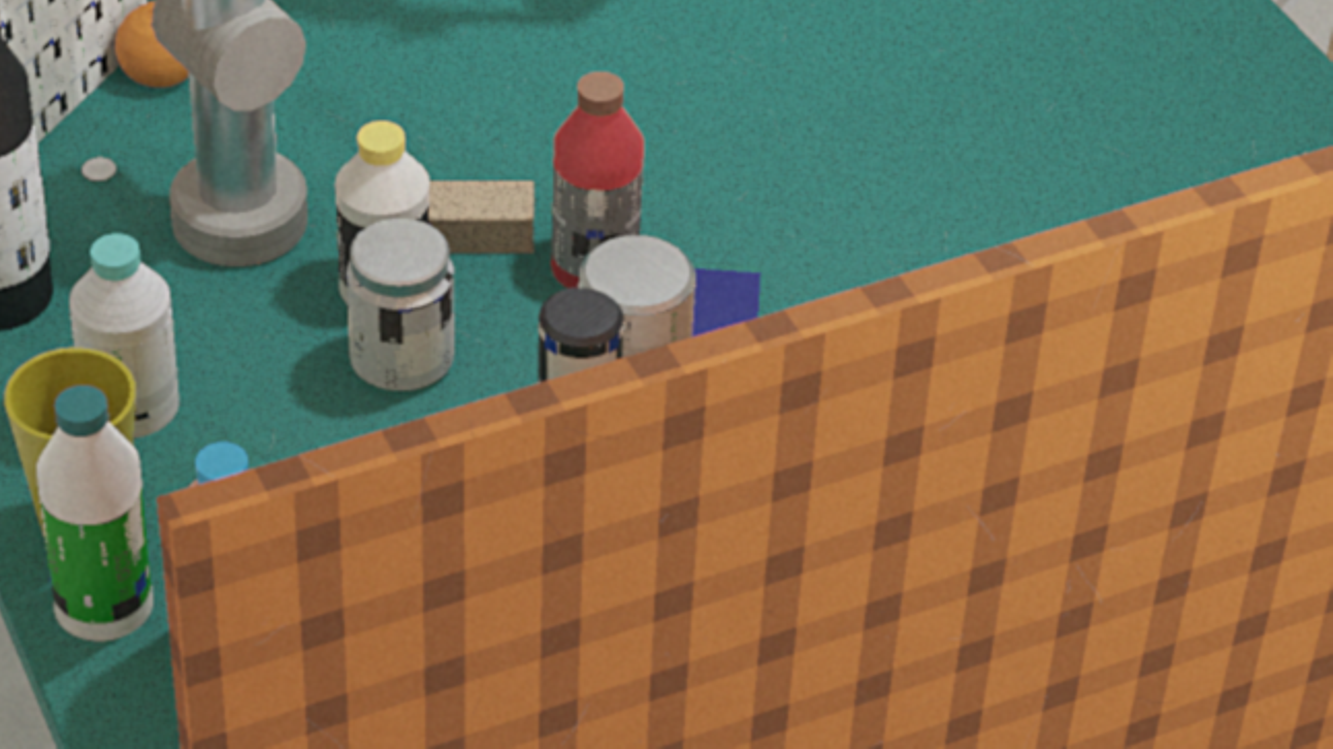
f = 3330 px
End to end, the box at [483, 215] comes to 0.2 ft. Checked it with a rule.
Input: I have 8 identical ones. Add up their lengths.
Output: 1.6 ft
